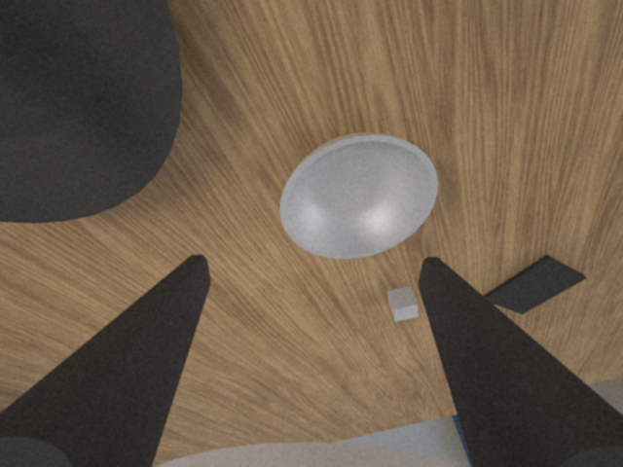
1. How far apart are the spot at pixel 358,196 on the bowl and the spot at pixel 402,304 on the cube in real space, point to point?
~11.5 cm
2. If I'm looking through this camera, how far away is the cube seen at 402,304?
~26.6 cm
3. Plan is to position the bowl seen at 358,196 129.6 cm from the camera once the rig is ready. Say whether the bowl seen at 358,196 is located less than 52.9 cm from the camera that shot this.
yes
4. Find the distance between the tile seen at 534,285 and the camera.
~29.1 cm
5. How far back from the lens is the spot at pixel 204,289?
~11.6 cm
